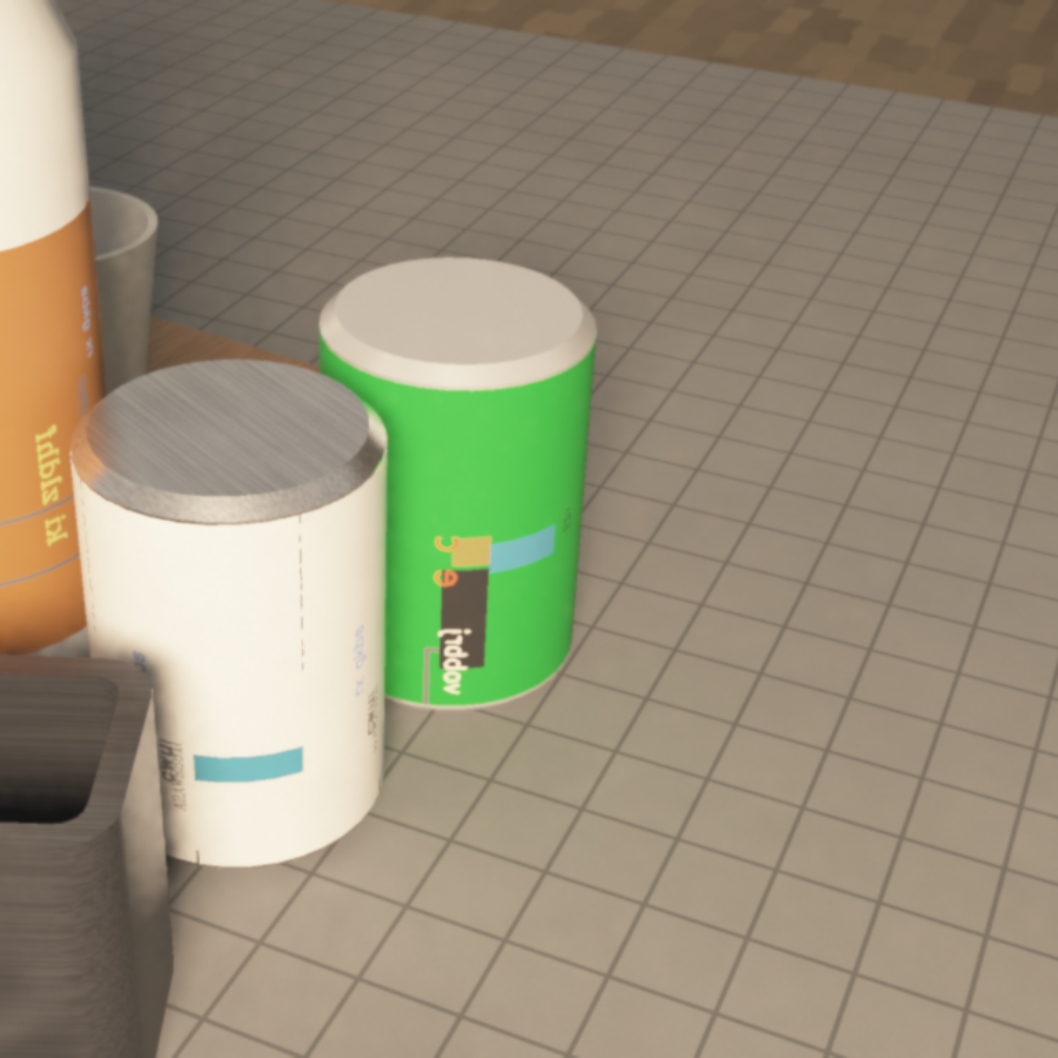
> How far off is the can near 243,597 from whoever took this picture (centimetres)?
Approx. 40 centimetres.
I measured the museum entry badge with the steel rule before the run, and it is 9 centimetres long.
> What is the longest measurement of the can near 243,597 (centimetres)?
Approx. 13 centimetres.
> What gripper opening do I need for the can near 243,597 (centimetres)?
Approx. 7 centimetres.
